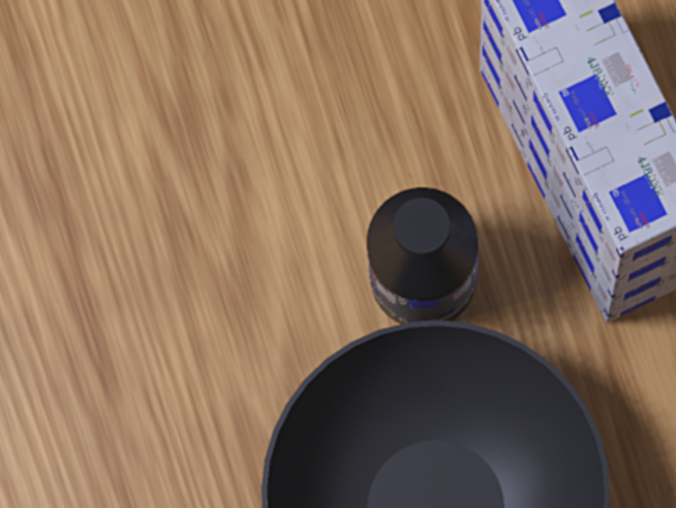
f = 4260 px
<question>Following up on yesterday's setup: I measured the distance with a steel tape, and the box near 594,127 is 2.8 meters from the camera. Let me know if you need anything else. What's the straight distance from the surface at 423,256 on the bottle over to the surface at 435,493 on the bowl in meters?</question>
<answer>0.2 meters.</answer>
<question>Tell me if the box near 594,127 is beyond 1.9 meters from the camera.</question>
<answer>Yes.</answer>
